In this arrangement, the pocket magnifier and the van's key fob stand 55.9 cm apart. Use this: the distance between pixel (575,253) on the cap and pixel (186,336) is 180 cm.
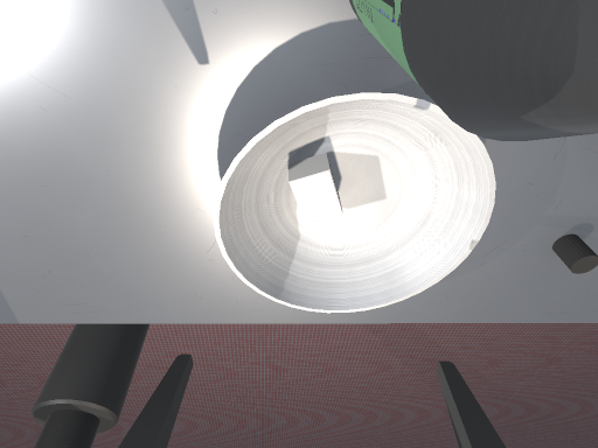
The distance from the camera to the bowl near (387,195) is 23.1 cm.
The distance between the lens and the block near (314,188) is 19.8 cm.
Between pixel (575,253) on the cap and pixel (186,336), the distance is 180 cm.
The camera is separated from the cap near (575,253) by 25.6 cm.
